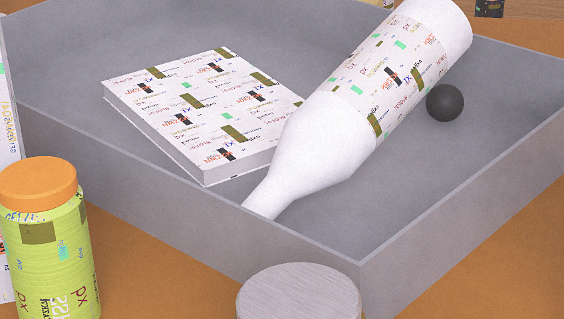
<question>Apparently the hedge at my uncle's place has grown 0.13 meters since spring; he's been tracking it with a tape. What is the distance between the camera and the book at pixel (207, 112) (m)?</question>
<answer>1.029</answer>
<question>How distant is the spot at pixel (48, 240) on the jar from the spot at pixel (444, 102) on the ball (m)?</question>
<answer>0.465</answer>
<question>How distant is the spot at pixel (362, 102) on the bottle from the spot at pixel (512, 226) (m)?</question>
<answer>0.172</answer>
